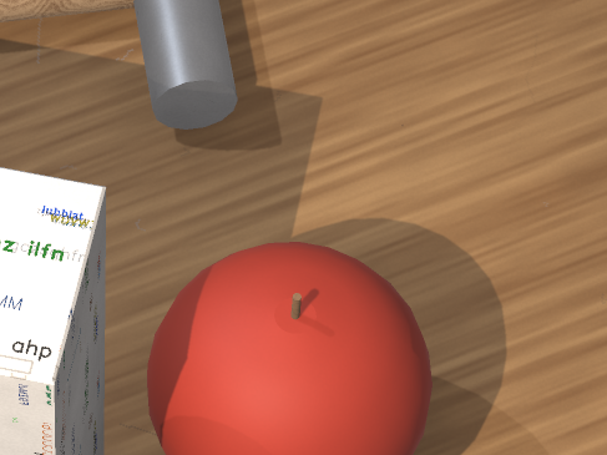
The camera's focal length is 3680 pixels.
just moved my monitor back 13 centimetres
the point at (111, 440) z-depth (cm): 110.5
